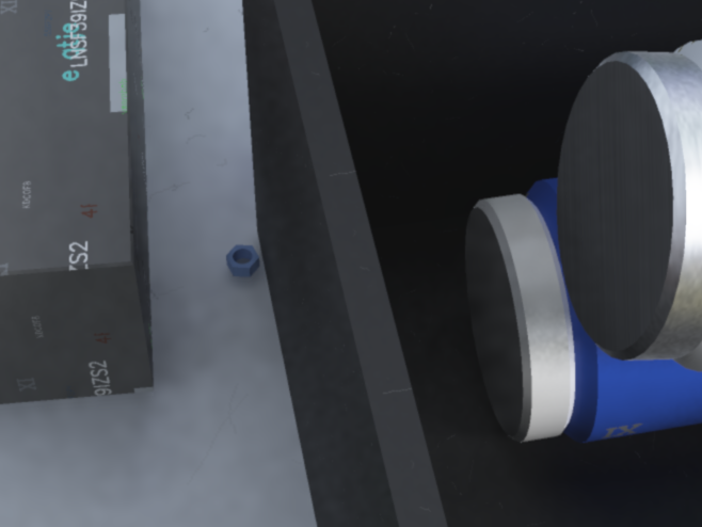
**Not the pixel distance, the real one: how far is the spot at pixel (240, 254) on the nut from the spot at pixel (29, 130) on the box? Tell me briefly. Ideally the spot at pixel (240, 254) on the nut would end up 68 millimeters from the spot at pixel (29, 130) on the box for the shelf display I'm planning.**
Straight line: 87 millimeters.

